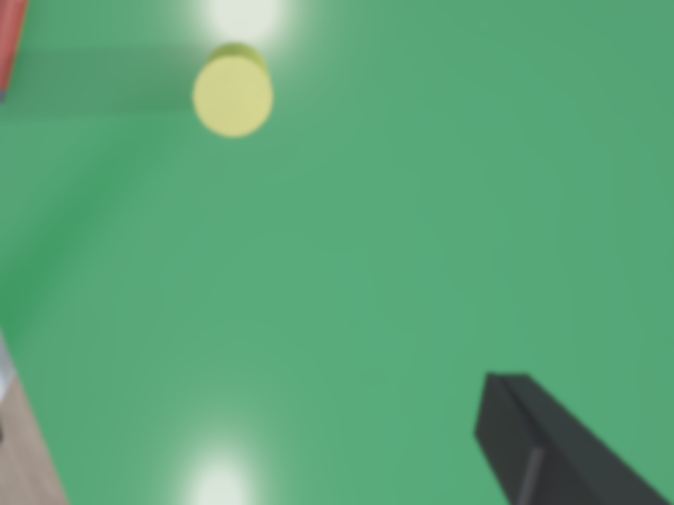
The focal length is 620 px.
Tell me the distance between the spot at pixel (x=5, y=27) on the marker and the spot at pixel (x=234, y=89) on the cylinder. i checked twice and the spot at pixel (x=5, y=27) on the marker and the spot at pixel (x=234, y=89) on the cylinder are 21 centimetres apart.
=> 21 centimetres
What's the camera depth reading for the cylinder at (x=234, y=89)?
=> Approximately 44.2 centimetres
